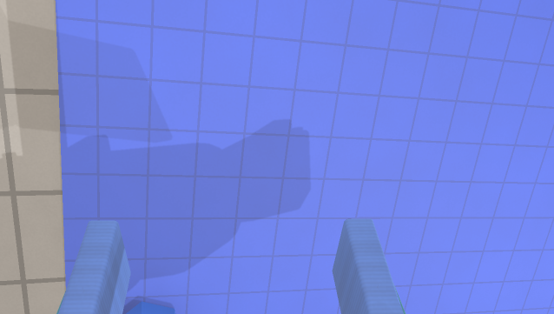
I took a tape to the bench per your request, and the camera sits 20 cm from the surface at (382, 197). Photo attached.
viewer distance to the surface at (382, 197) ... 20 cm.
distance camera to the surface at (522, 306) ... 24.7 cm.
